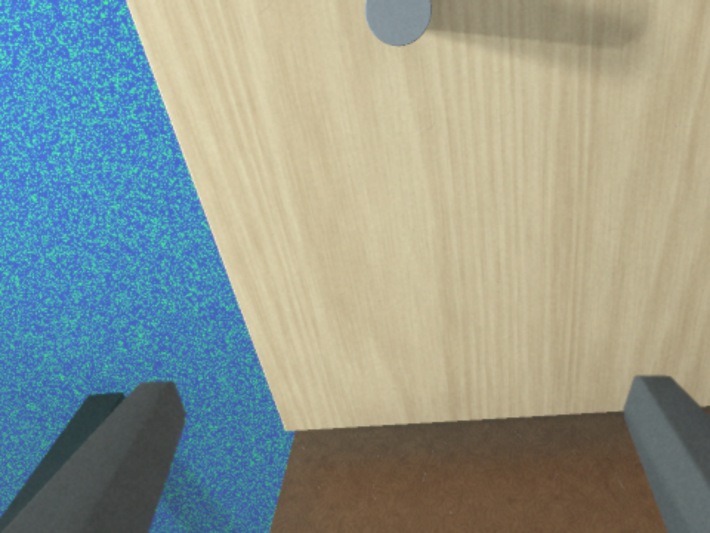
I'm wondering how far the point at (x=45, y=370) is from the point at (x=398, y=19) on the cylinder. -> 1990 mm
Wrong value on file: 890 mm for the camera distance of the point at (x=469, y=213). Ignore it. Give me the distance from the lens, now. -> 477 mm
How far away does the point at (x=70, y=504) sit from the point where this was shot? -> 87 mm
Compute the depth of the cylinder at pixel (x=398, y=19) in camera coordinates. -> 326 mm
